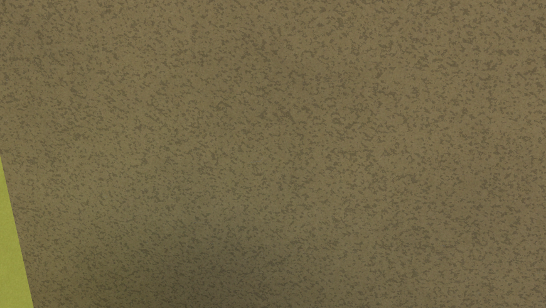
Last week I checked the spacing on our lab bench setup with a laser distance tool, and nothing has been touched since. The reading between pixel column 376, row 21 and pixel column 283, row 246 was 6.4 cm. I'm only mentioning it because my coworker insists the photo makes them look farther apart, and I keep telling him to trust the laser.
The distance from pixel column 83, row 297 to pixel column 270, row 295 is 4.6 cm.
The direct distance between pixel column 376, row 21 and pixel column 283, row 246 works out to 6.4 cm.
